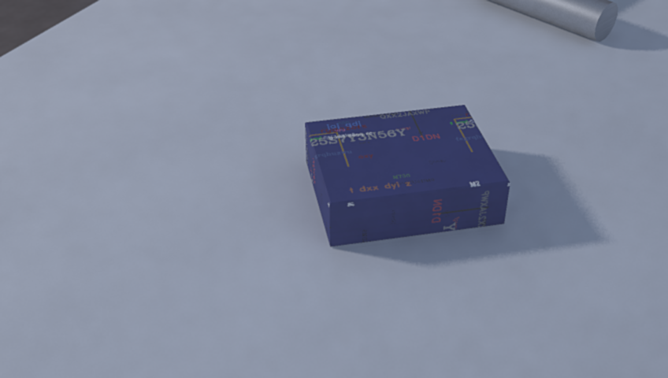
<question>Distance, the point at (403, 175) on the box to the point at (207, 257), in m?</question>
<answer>About 0.1 m</answer>
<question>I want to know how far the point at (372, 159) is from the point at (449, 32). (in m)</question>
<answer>About 0.194 m</answer>
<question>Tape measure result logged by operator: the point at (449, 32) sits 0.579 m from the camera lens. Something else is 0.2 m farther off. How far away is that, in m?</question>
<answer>0.779 m</answer>
